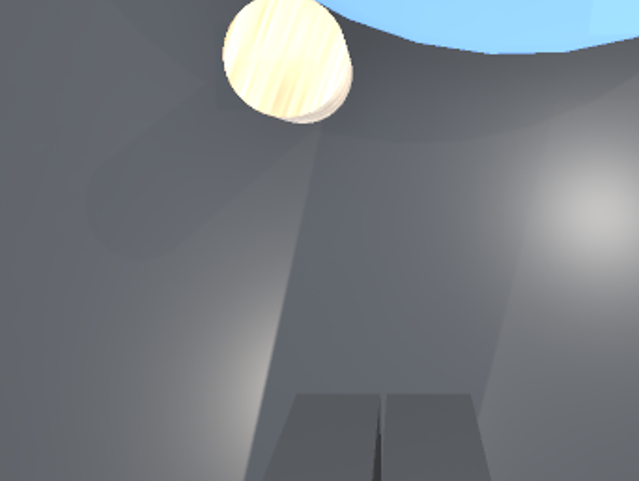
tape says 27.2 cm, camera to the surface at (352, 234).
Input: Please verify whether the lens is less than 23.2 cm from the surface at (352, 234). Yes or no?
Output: No
